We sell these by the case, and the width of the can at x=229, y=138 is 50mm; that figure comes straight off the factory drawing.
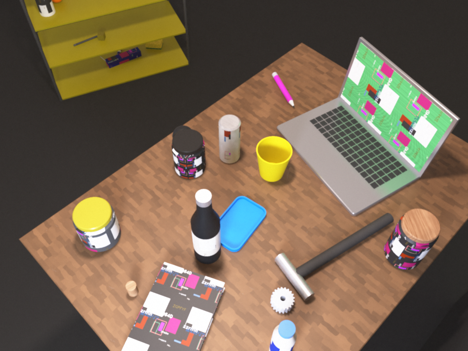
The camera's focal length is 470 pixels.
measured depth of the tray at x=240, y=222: 1080mm
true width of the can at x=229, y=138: 50mm
